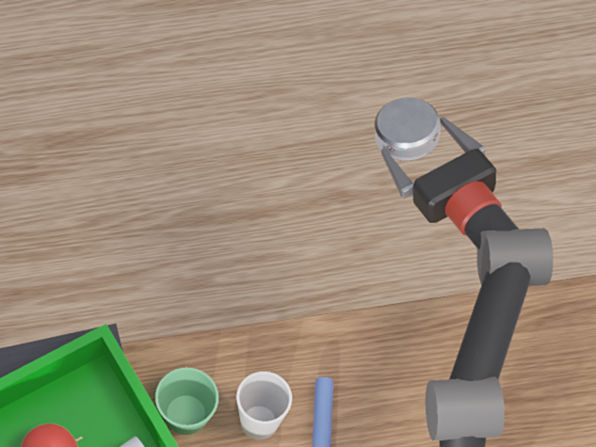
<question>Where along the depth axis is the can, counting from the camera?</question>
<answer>about 1.97 meters</answer>
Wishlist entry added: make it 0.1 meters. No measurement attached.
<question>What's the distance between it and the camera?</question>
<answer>about 1.97 meters</answer>
